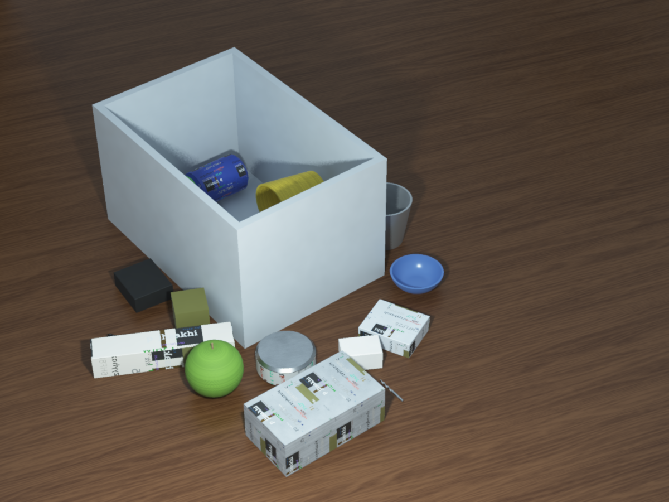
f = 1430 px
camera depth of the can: 199 cm
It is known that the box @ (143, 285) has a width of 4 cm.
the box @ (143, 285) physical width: 4 cm
